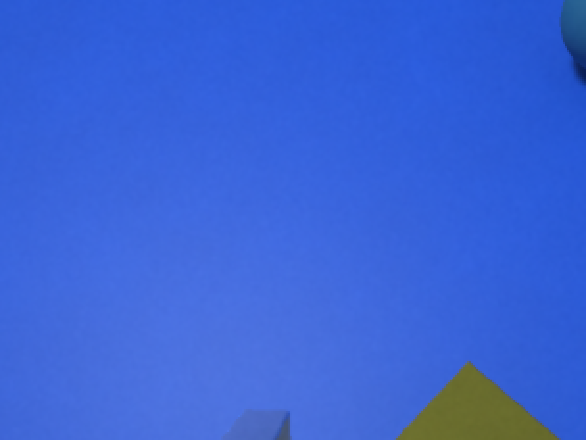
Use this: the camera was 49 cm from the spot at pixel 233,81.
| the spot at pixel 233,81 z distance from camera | 49 cm |
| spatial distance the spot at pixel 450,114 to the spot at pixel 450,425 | 22.8 cm |
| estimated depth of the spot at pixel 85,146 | 48.9 cm |
